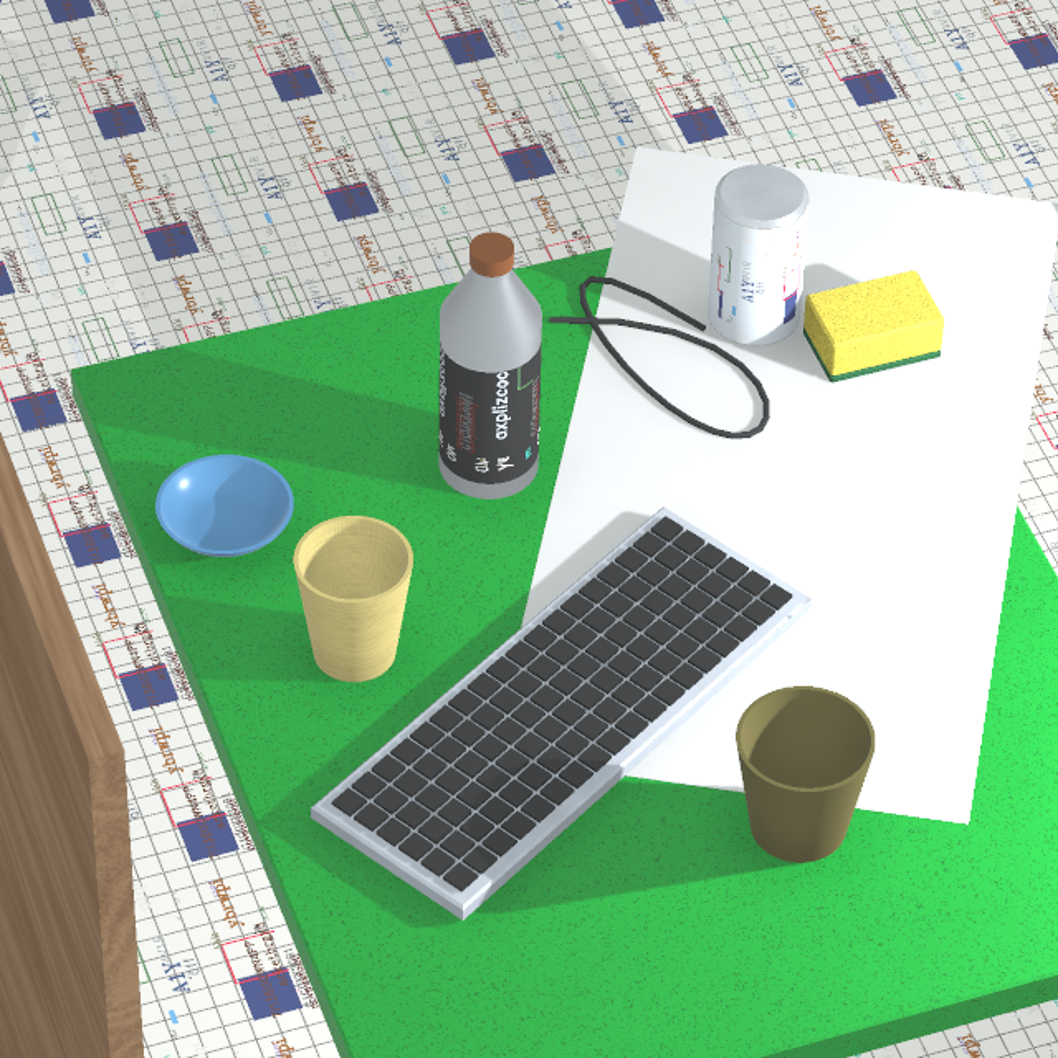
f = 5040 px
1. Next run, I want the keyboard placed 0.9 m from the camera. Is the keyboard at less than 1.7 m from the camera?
No.
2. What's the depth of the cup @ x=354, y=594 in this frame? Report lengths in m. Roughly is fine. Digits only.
3.4
